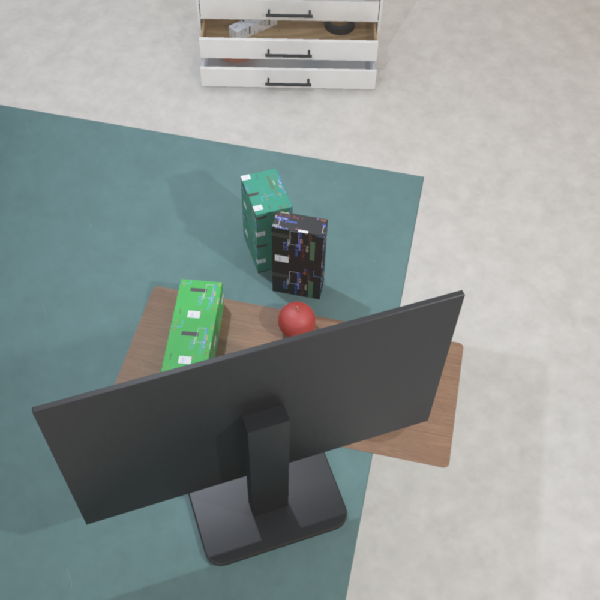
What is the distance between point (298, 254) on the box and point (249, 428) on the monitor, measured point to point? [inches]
Straight line: 17.7 inches.
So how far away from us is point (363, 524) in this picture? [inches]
80.6 inches, roughly.
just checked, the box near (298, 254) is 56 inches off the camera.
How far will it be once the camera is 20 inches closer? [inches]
It works out to 36 inches.
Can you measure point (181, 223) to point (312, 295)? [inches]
It comes to 11.9 inches.
